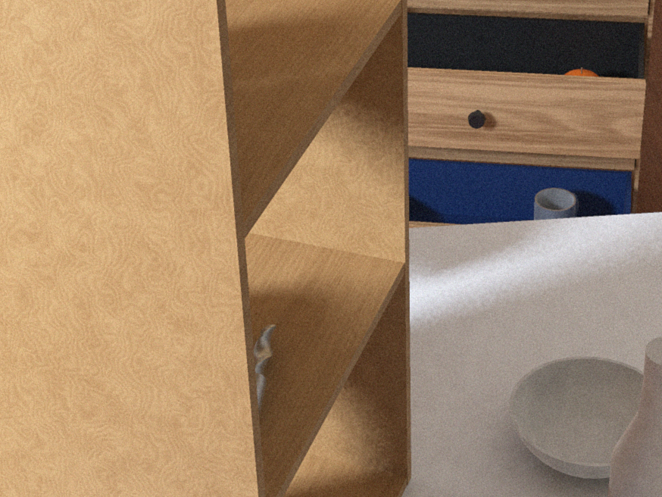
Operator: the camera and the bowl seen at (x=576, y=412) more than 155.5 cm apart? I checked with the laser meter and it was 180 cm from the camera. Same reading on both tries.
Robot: yes
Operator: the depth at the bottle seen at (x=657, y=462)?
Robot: 143.1 cm
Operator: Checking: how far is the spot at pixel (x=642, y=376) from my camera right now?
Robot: 177.4 cm
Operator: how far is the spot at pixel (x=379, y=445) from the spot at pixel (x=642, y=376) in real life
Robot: 30.4 cm
